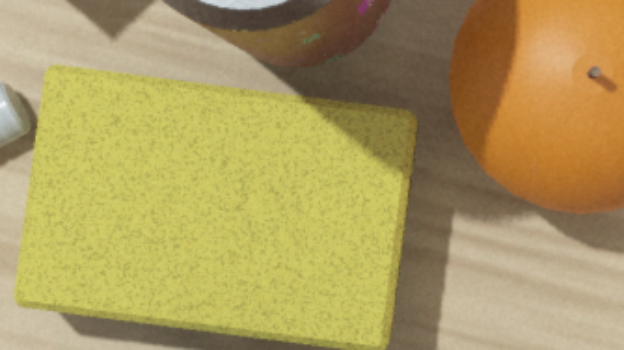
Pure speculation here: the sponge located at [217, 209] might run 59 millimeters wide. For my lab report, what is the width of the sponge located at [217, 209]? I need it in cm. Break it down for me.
Distance ~ 44.9 cm
Edges: (200, 330), (232, 88)
Apparent size = sqrt((232 - 200)**2 + (330 - 88)**2) = 244 px
Focal length ~ 1750 px
Actual size = distance * apparent size / focal length = 44.9 * 244 / 1750 = 6.3 cm
